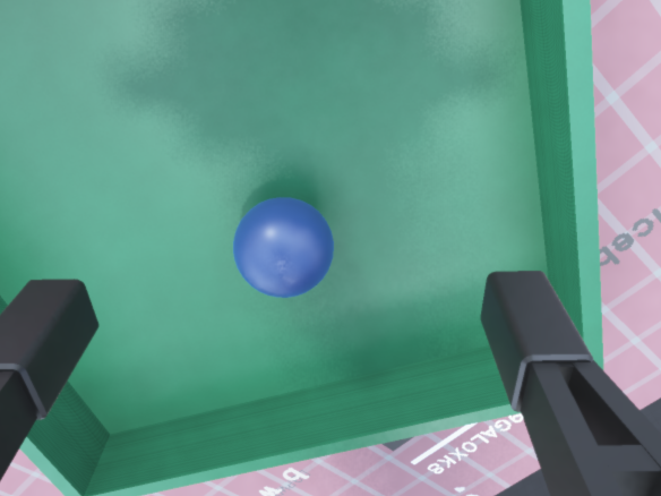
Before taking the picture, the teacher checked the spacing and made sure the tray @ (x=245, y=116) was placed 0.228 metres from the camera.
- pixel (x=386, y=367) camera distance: 0.306 metres
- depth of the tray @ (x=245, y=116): 0.228 metres
